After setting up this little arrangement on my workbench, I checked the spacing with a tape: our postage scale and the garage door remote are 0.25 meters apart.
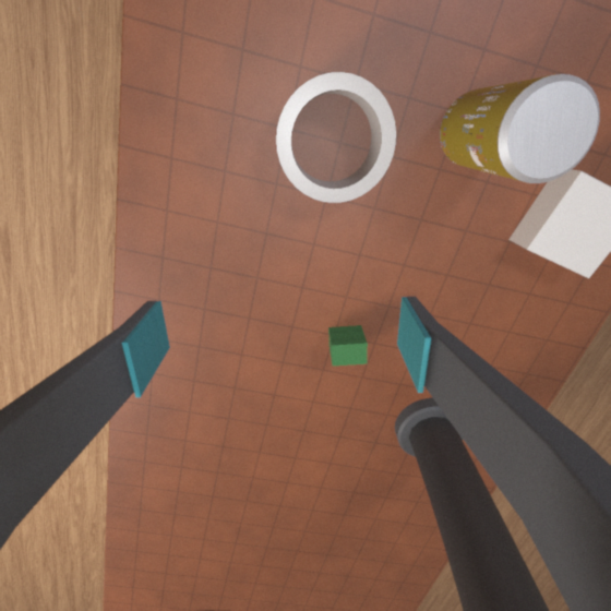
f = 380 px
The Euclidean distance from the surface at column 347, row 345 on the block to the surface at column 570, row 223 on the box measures 0.245 meters.
